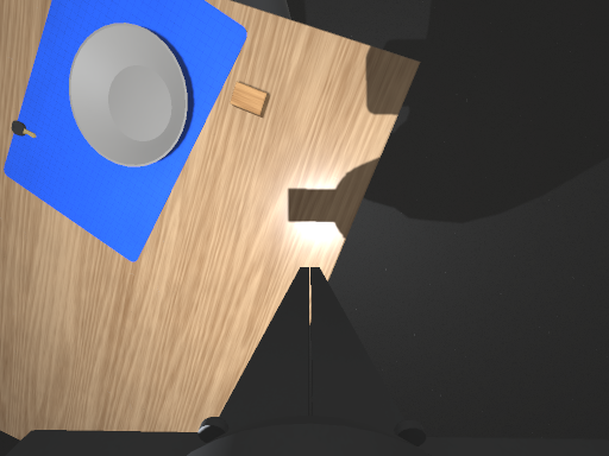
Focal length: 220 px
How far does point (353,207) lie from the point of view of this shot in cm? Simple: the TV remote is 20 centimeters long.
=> 30.8 centimeters
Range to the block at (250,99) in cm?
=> 28.6 centimeters
